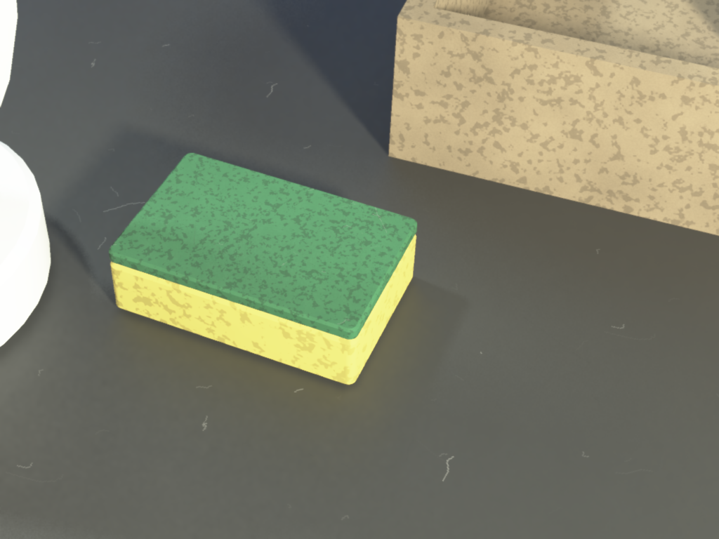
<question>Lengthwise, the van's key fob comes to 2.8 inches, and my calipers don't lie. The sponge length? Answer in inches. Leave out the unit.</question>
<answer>4.3</answer>
